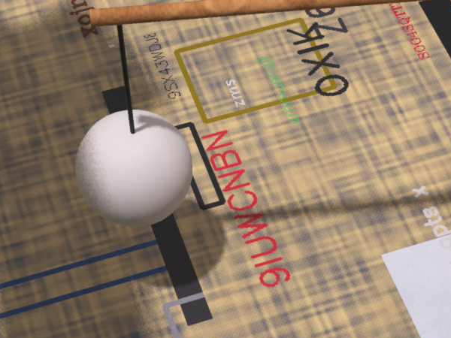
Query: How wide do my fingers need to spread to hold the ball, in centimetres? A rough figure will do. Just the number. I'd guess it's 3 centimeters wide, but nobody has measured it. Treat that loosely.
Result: 4
